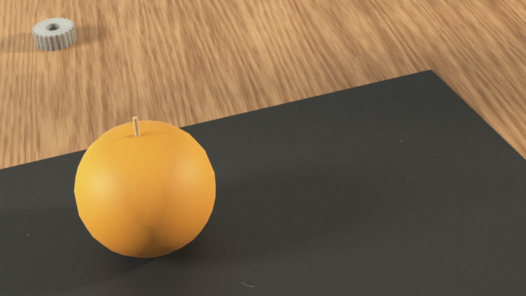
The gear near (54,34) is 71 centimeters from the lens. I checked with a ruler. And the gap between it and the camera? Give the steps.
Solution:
Distance from the camera = 71.0 cm, as given
Answer: 71.0 cm
